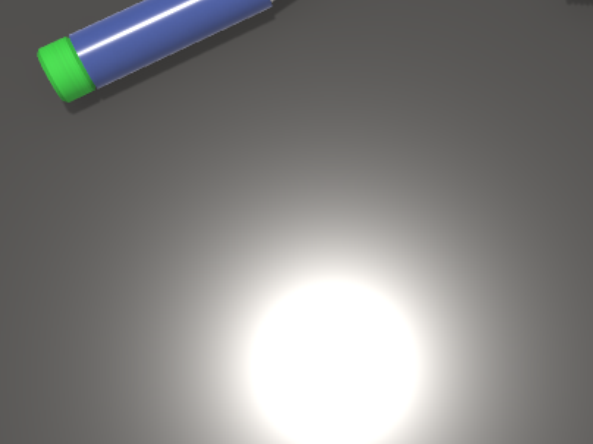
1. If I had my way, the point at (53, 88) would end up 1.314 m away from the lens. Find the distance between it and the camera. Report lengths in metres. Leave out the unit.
0.281
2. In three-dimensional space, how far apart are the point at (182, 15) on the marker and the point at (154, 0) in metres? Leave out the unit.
0.008
